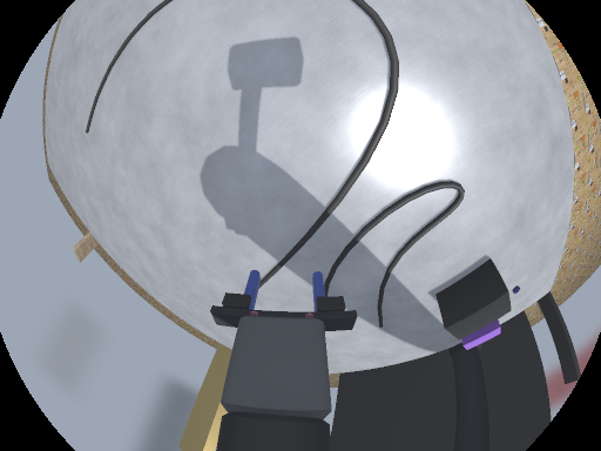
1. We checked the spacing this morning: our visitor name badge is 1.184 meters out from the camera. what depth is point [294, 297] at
0.25 meters
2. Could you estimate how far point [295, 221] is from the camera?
0.178 meters
